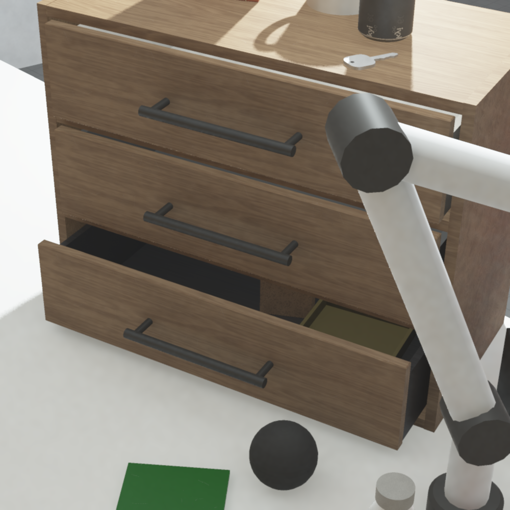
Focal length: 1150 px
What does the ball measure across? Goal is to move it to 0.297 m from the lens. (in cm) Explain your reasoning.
Distance ≈ 109.4 cm
Endpoints: (249, 455), (317, 455)
Size in pixels = 317 − 249 = 68 px
Physical size = distance × size in pixels ÷ focal length = 109.4 × 68 ÷ 1150 = 6.5 cm
